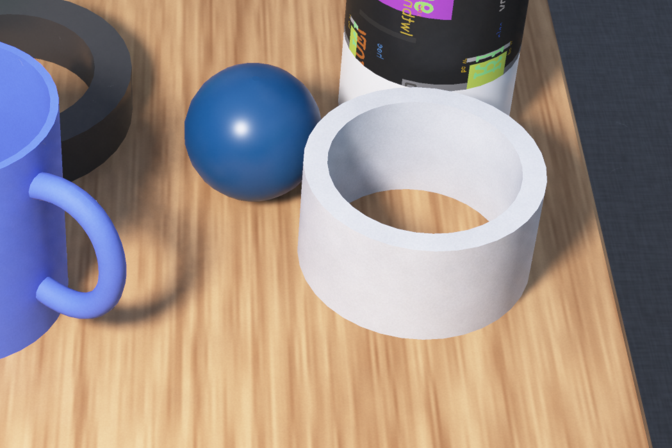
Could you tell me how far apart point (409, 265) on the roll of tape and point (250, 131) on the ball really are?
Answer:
approx. 0.088 m
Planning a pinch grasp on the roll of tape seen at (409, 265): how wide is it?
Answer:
approx. 0.092 m
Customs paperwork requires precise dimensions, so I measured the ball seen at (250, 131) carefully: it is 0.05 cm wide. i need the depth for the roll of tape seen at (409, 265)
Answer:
approx. 0.673 m
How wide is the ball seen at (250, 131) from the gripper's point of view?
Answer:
Roughly 0.05 m. The 0.05 cm figure must have the wrong number or unit.
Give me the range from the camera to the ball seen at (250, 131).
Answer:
approx. 0.714 m
